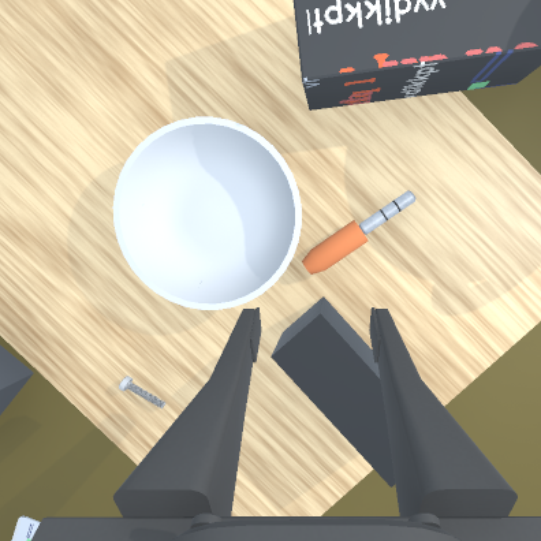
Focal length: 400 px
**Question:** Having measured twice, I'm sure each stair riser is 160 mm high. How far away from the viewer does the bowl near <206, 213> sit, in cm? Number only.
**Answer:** 20.4

